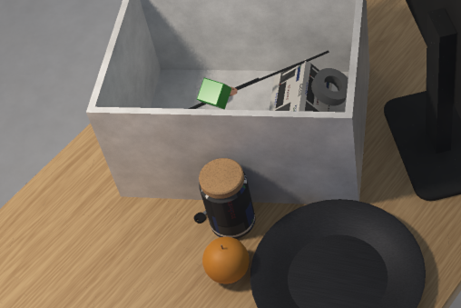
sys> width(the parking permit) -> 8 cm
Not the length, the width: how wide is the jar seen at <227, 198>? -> Measured across, the jar seen at <227, 198> comes to 7 cm.
